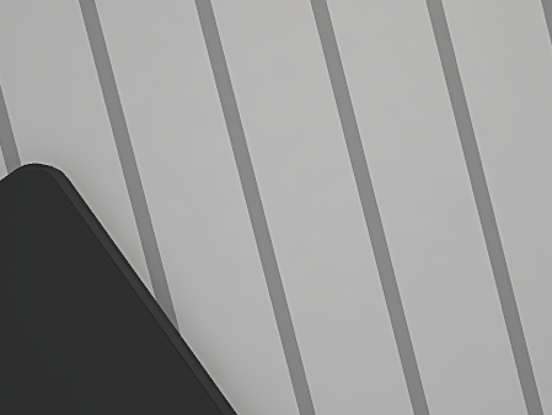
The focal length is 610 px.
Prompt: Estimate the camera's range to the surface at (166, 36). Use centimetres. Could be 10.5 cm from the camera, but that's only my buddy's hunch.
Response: about 20 cm

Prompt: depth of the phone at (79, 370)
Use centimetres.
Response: about 19.1 cm

